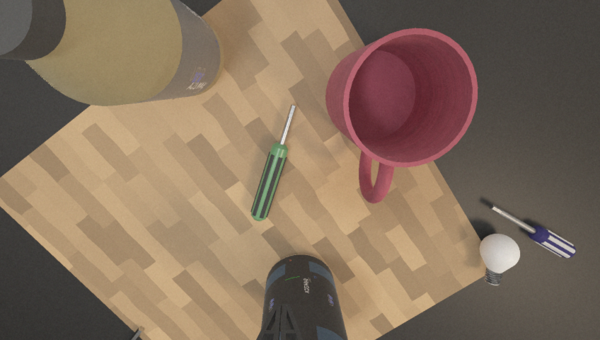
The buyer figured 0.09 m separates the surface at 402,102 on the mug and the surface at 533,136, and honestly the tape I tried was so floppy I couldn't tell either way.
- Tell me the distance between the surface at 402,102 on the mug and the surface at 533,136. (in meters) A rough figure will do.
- About 0.13 m.
